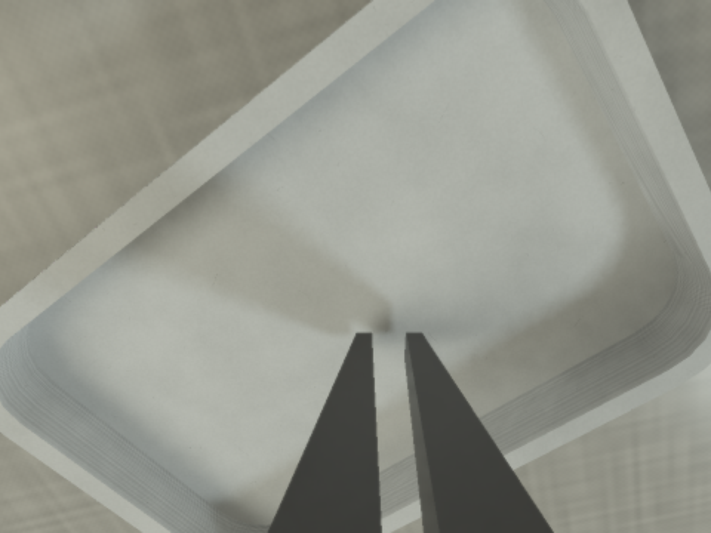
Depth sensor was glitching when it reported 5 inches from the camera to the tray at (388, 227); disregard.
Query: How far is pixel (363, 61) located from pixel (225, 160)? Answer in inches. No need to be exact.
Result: 2
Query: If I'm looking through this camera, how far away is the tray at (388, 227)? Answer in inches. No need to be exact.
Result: 6
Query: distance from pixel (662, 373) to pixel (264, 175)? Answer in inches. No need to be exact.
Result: 5
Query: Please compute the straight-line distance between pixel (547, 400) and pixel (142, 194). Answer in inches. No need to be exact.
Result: 6
